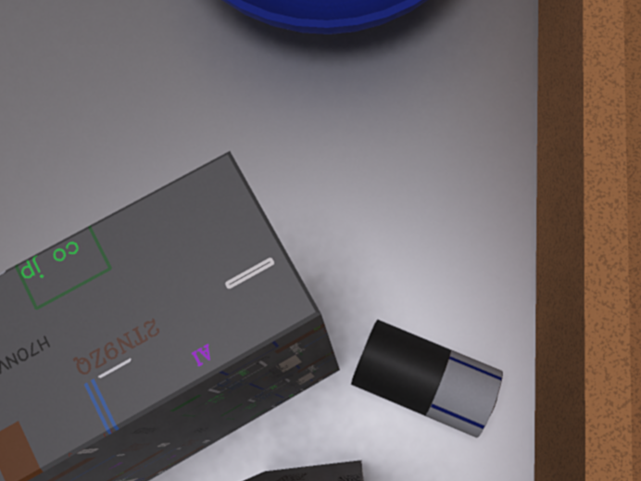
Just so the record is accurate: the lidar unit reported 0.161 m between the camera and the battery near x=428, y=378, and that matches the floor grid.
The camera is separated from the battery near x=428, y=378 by 0.161 m.
